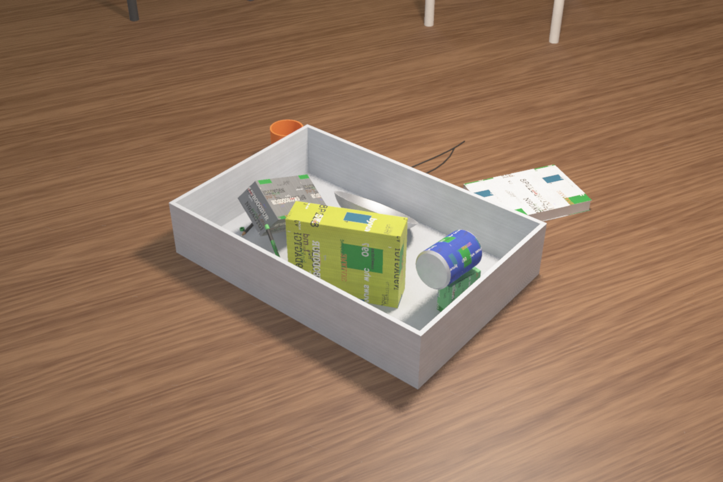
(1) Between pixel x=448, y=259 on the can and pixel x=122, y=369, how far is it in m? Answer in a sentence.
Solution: That's roughly 0.59 m.
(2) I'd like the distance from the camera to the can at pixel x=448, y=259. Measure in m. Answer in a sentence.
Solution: It's roughly 1.53 m from the lens.
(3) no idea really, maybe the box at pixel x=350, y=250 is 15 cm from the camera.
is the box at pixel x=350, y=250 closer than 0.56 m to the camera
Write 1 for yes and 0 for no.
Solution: 0
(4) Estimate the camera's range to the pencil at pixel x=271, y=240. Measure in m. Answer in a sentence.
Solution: It's roughly 1.68 m from the lens.
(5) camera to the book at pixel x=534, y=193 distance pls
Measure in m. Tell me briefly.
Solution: 1.92 m.
